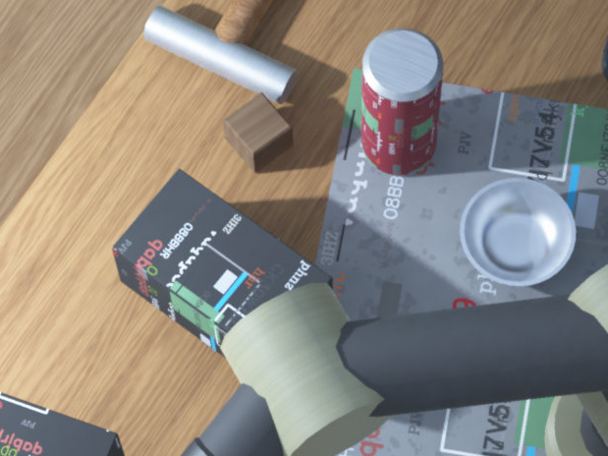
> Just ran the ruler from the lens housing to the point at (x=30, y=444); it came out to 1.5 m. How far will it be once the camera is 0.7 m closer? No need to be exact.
0.8 m
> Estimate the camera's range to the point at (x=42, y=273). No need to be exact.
1.6 m
